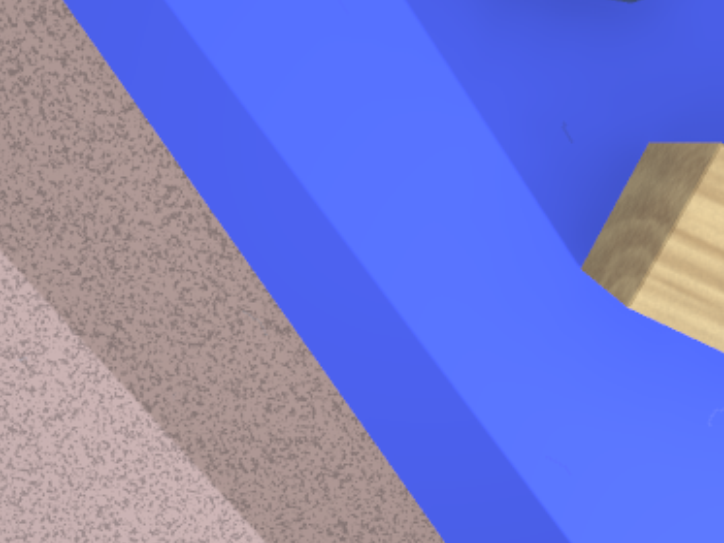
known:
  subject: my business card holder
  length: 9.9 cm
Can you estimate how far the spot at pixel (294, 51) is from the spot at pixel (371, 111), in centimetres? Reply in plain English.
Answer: Around 2.4 cm.
